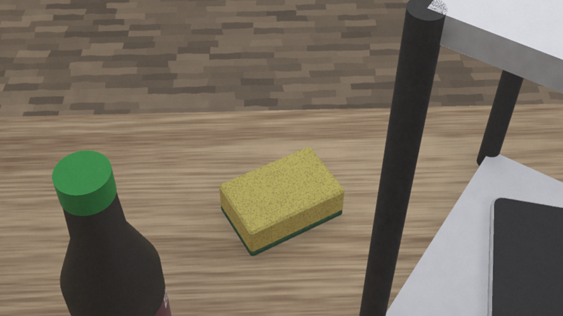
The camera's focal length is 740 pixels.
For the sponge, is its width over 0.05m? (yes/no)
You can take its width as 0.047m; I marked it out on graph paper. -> no
